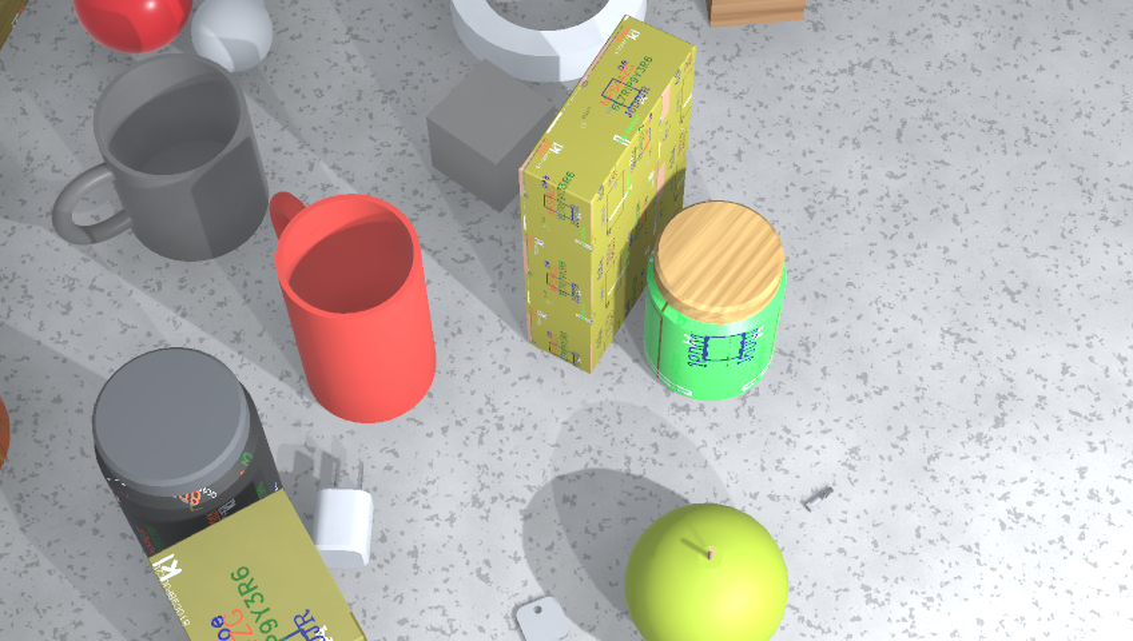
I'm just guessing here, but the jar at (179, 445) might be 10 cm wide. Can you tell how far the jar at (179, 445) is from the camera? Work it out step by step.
Actual span ≈ 7.2 cm
Edge pixels: (104, 475), (253, 401)
Span in pixels = √((253 - 104)² + (475 - 401)²) = 166 px
Focal length ≈ 1970 px
Distance = focal length · actual span / span in pixels = 1970 · 7.2 / 166 = 85.4 cm
